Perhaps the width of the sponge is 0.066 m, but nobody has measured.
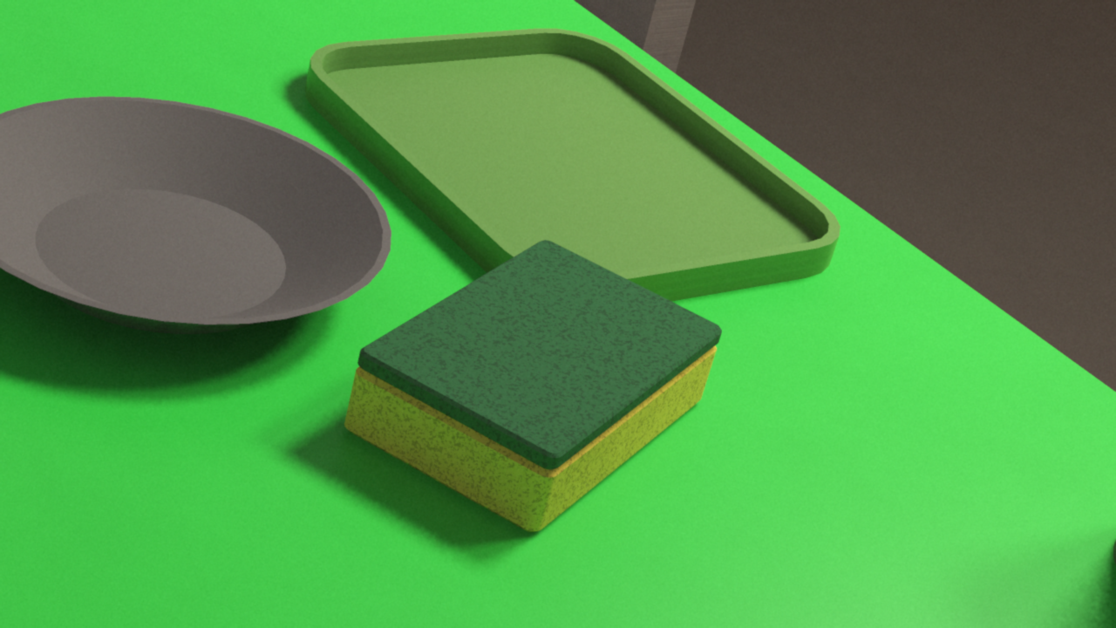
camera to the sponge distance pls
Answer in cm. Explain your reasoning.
True size: about 8.3 cm
Opposite edges: (419, 314), (647, 442)
Size in the image = sqrt((647 - 419)^2 + (442 - 314)^2) = 261 px
Focal length: about 2110 px
Distance from the camera = focal length * true size / size in the image = 2110 * 8.3 / 261 = 67.1 cm
